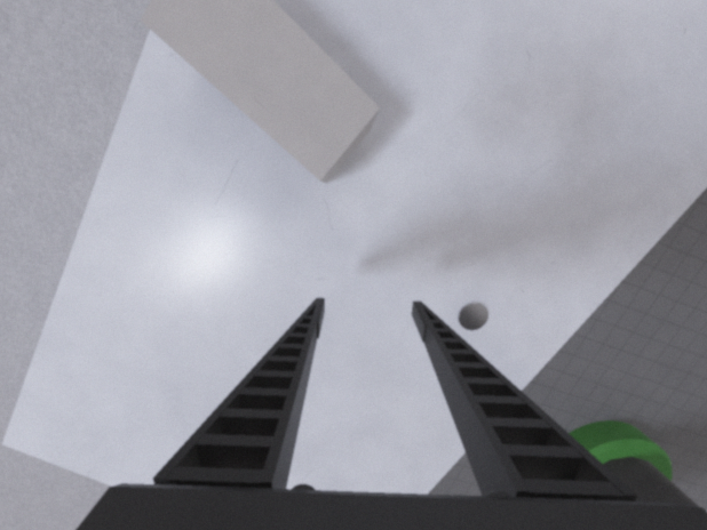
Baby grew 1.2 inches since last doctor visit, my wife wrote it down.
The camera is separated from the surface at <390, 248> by 7.2 inches.
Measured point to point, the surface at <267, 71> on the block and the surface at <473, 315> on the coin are 7.5 inches apart.
